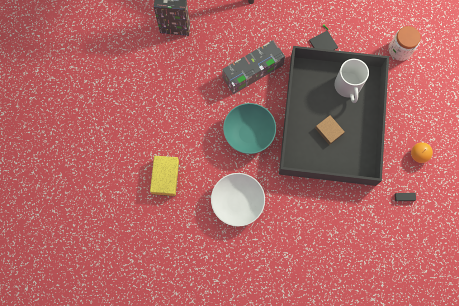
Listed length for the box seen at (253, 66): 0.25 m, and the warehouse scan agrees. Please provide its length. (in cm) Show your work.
Actual size = 25.0 cm (as stated)
No estimate is needed, so the answer is 25.0 cm.
